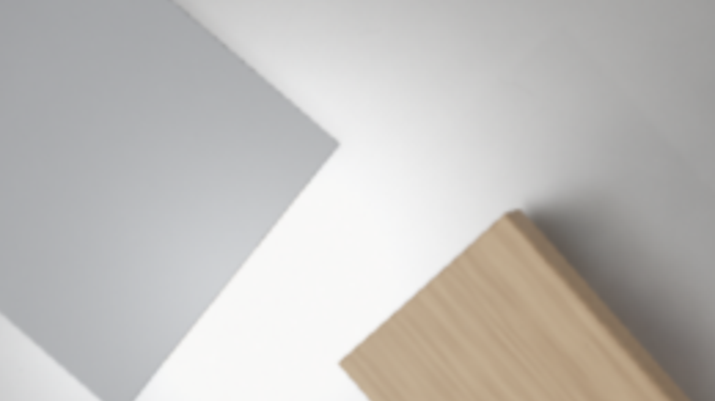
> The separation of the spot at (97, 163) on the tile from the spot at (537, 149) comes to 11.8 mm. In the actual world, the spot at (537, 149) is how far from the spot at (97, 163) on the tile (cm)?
It looks closer to 11.8 cm, so I'd double-check that 11.8 mm.
